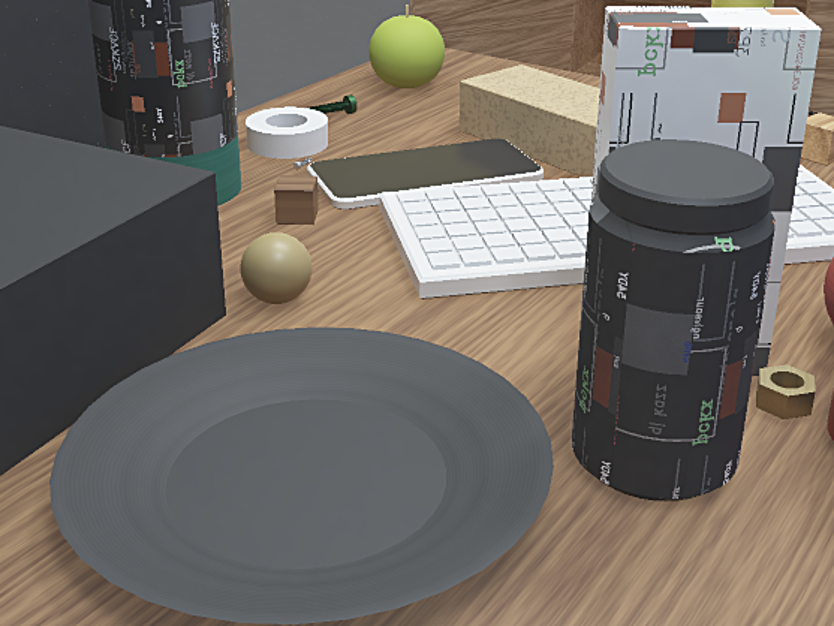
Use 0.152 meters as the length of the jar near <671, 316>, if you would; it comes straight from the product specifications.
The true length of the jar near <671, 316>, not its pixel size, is 0.152 meters.
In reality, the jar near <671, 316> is 0.072 meters wide.
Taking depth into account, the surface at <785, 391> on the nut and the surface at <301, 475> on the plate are 0.232 meters apart.
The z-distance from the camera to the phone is 0.819 meters.
